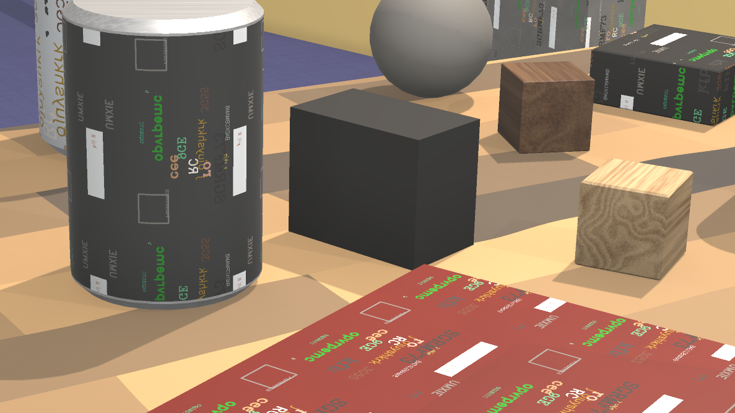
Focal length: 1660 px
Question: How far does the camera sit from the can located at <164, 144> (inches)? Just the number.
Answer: 23.3

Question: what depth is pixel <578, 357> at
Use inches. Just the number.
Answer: 20.8

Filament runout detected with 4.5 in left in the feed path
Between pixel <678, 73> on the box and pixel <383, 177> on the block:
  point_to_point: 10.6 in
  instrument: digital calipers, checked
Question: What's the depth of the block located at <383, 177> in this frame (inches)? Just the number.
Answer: 26

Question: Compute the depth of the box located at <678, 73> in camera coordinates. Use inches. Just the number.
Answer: 34.3

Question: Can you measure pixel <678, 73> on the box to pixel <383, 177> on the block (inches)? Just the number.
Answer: 10.6

